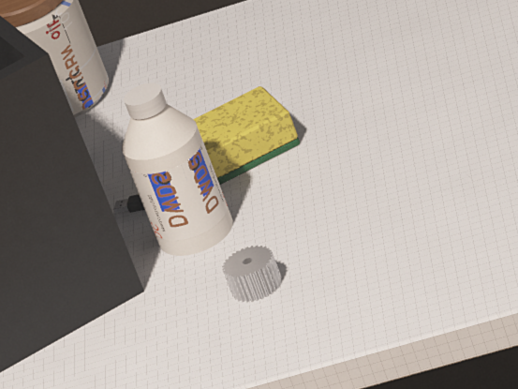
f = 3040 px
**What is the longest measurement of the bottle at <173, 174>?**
Approximately 14 cm.

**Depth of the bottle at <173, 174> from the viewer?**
Approximately 231 cm.

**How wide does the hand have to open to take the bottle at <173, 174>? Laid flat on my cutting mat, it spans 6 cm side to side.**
6 cm.

